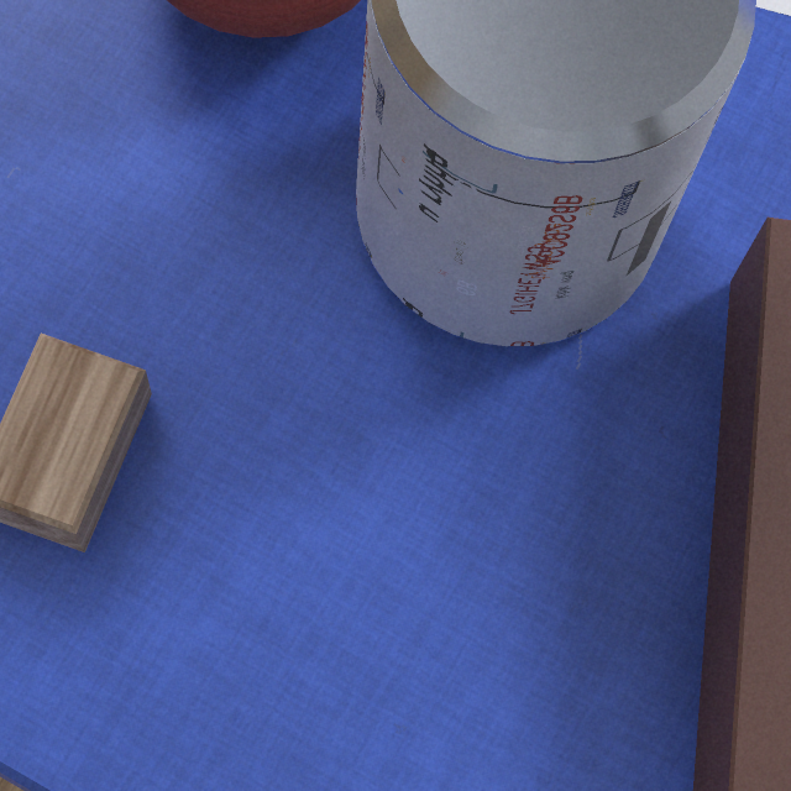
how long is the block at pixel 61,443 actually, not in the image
1.7 inches
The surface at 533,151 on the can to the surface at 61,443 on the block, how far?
5.2 inches
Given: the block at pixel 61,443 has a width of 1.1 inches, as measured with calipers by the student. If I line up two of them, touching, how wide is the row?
2.2 inches
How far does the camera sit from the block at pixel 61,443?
16.4 inches
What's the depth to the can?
13.8 inches
